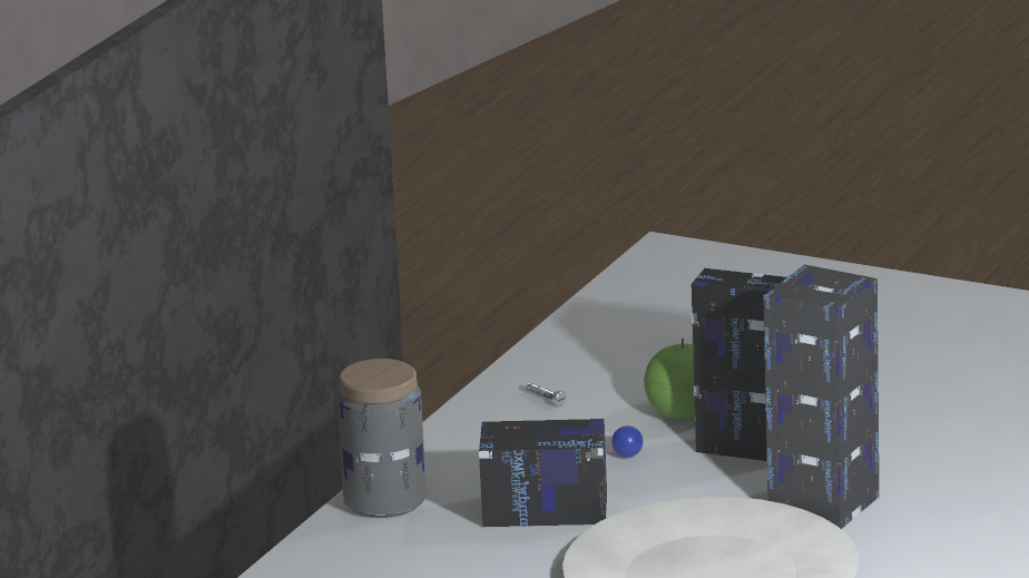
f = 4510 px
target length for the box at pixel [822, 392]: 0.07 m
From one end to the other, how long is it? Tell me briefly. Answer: About 0.23 m.
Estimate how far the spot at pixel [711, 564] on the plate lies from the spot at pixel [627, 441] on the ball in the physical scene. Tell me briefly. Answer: Approximately 0.24 m.
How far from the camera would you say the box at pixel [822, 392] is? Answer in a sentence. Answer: It's about 4.06 m away.
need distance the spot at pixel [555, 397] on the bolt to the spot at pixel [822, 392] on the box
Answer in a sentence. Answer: The distance is about 0.39 m.
